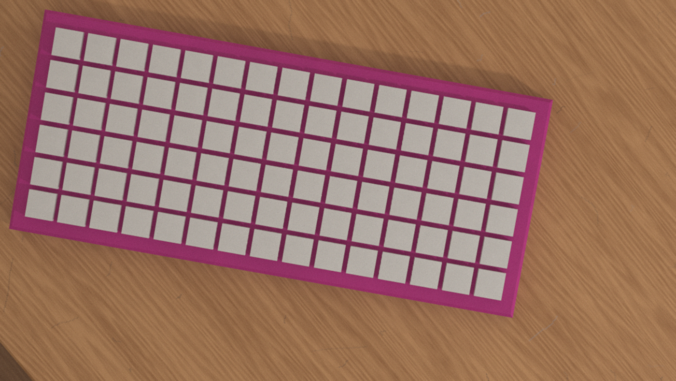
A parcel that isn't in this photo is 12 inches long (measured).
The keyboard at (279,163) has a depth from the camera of 23.4 inches.
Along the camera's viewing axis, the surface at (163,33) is 23.2 inches out.
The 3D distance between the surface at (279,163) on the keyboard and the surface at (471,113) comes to 4.5 inches.
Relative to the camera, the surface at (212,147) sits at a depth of 23.2 inches.
